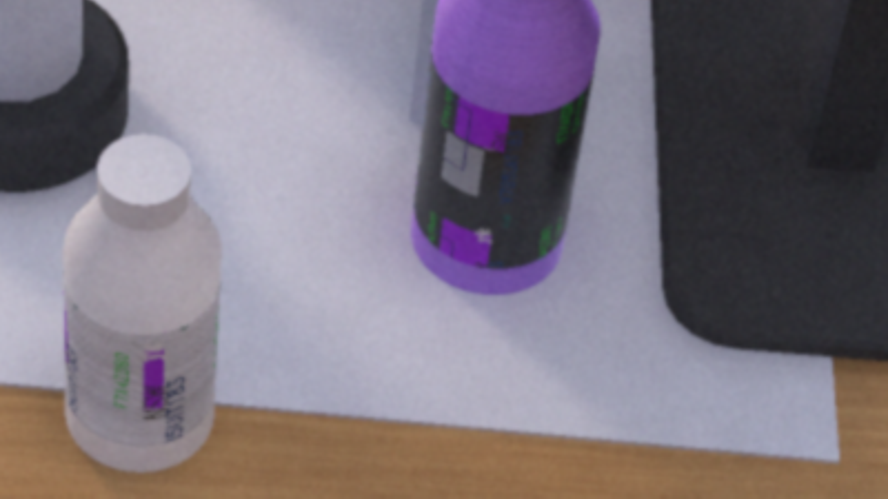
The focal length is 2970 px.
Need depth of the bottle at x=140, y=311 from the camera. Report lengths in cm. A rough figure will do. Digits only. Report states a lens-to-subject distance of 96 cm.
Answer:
96
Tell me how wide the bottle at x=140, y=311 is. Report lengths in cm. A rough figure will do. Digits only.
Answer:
5
